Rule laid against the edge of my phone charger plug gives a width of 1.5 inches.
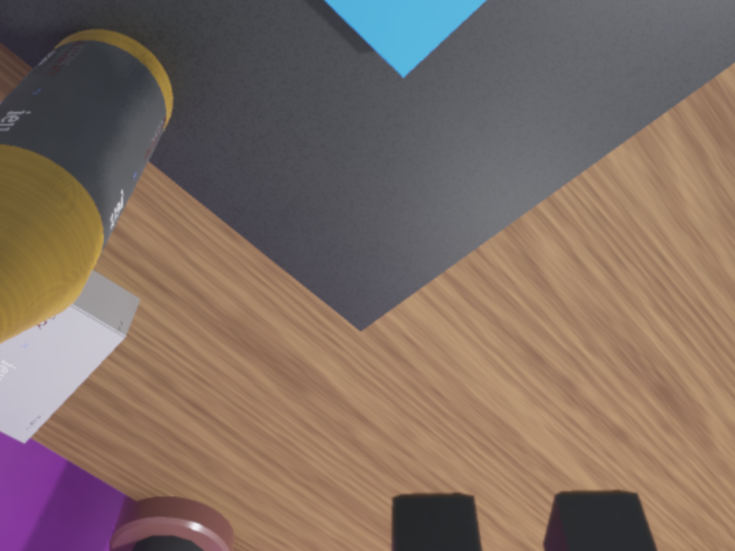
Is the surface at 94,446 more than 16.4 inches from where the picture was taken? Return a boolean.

True

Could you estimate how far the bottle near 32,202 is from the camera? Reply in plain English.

Somewhere near 9 inches.

